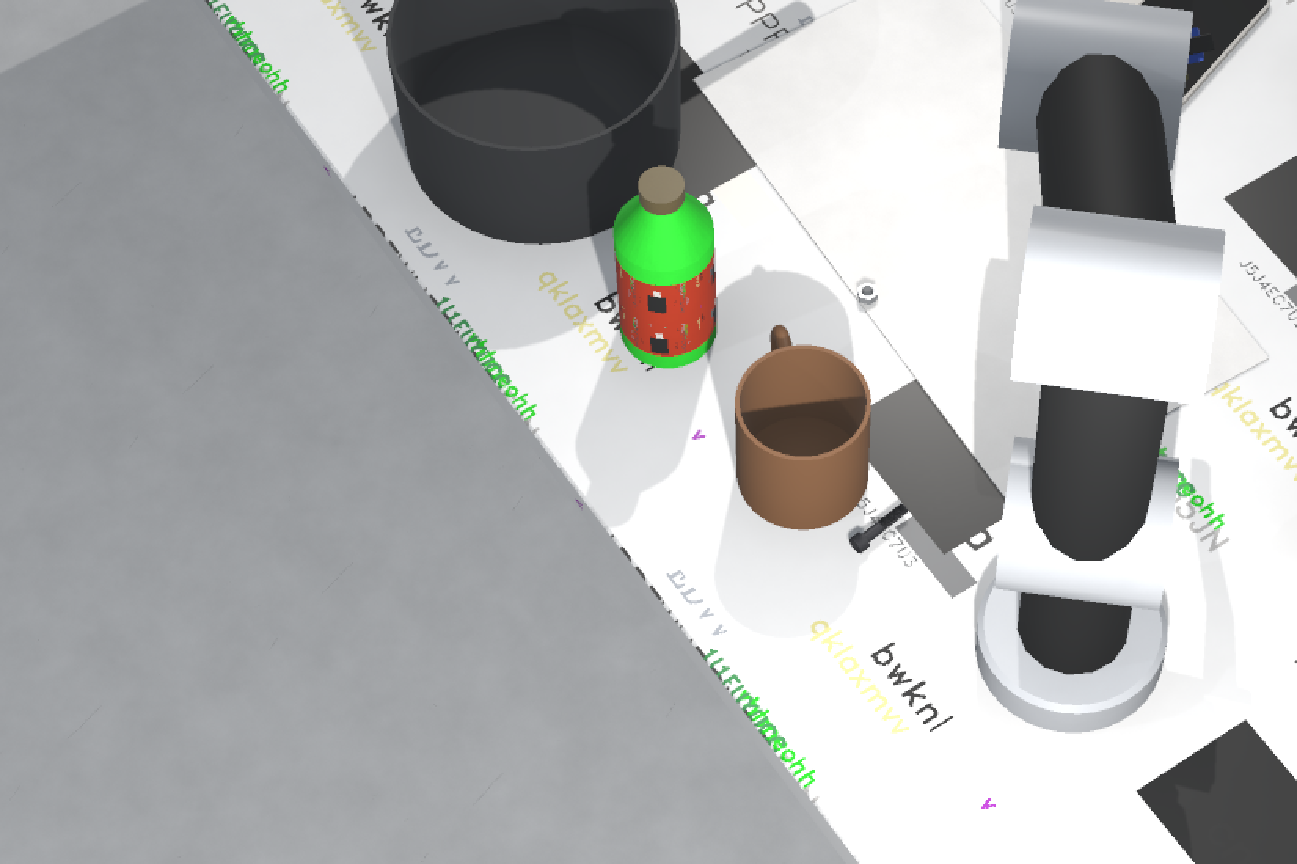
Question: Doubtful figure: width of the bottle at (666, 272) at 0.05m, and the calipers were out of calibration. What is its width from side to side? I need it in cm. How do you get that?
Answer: Distance from the camera: about 234.7 cm
Edges: (616, 268), (715, 265)
Span in the image = sqrt((715 - 616)^2 + (268 - 265)^2) = 99 px
Focal length: about 3580 px
True span = distance from the camera * span in the image / focal length = 234.7 * 99 / 3580 = 6.5 cm
